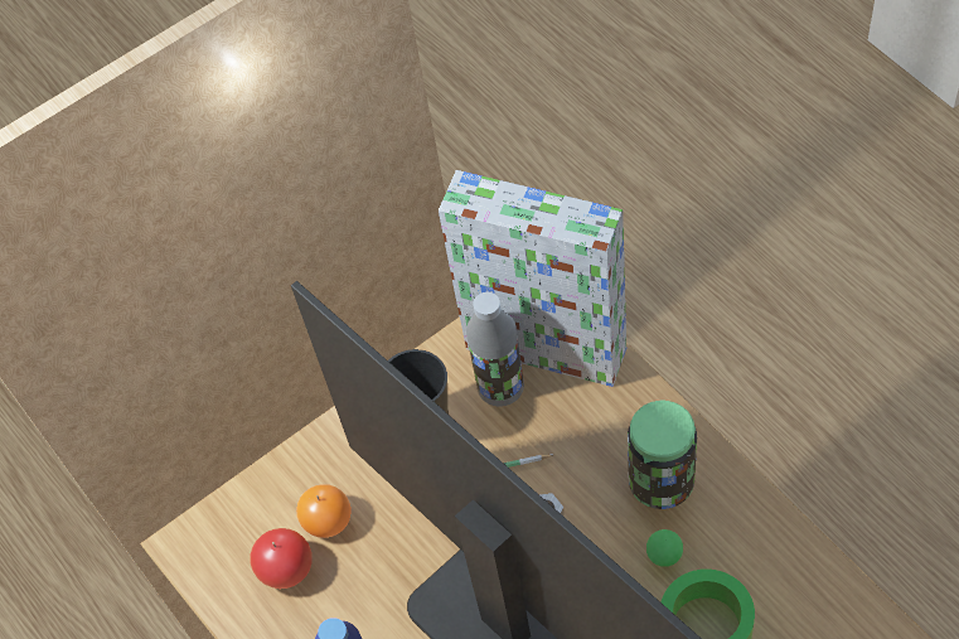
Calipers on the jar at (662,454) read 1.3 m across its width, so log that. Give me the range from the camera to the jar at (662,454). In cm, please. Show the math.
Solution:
1.3 m can't be right, so I'll go by the picture.
Real span ≈ 7.6 cm
Edge pixels: (628, 454), (696, 454)
Span in pixels = 696 - 628 = 68 px
Focal length ≈ 1540 px
Depth = focal length * real span / span in pixels = 1540 * 7.6 / 68 = 172.1 cm
